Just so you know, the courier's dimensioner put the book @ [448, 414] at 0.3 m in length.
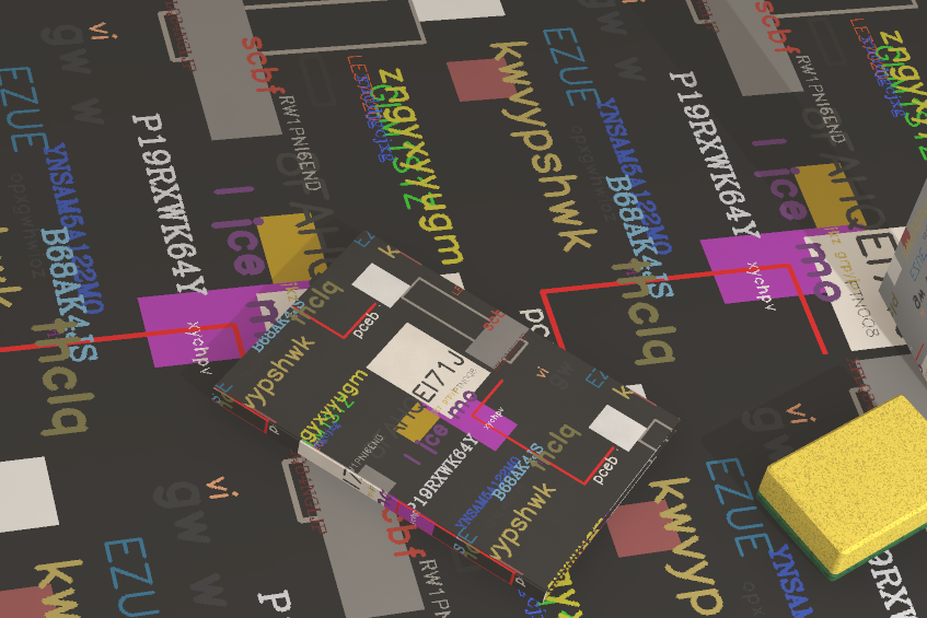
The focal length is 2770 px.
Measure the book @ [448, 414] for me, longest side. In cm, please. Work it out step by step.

True size ≈ 30.0 cm (from the question)
So the length is 30.0 cm.
